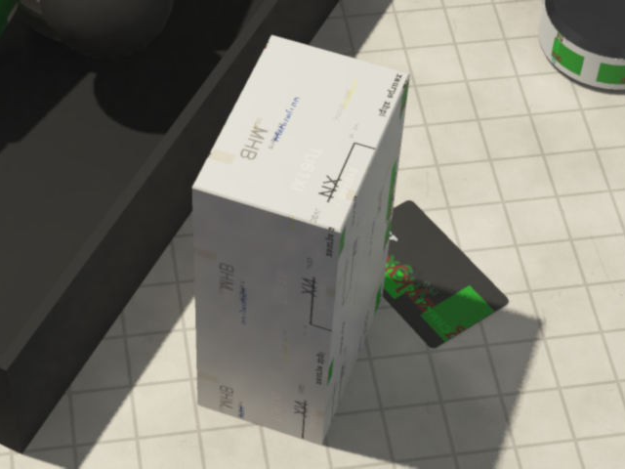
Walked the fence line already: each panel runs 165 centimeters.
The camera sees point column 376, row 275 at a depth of 84 centimeters.
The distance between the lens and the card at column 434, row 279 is 90 centimeters.
